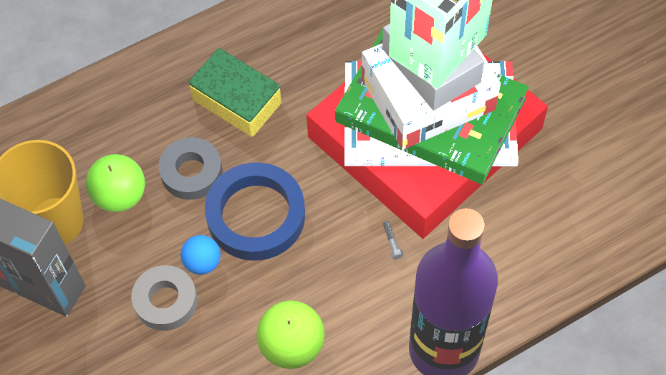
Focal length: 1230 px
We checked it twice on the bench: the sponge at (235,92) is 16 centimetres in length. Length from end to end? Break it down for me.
Physical size = 16.0 cm (given)
So the length is 16.0 cm.
